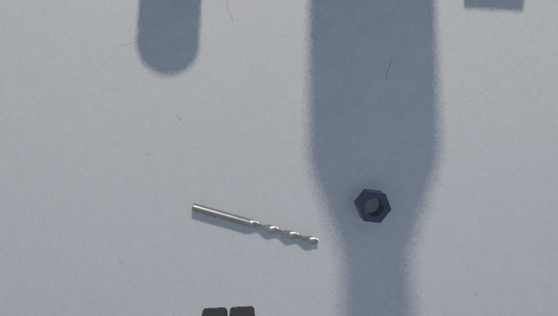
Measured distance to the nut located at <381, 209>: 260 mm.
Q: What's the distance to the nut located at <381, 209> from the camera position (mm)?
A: 260
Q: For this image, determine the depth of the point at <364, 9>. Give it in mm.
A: 248
